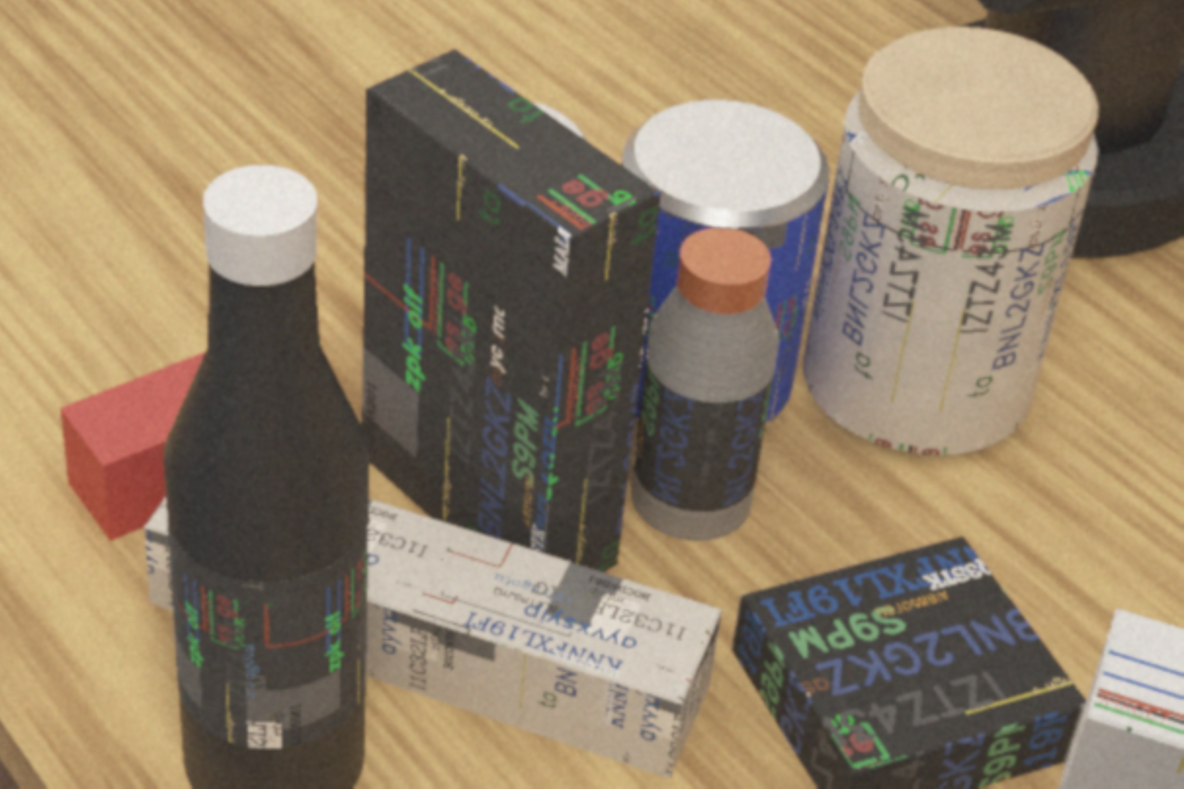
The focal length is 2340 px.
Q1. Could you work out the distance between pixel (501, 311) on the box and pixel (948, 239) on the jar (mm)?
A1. 167 millimeters

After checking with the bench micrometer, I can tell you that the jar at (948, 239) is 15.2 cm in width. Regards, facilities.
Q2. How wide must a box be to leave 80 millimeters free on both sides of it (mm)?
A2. 312 millimeters

